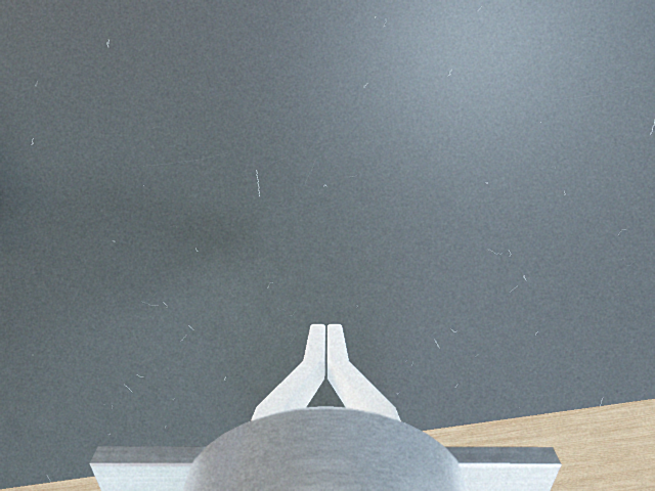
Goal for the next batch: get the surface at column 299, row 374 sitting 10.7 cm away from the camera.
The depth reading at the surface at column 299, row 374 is 15.2 cm.
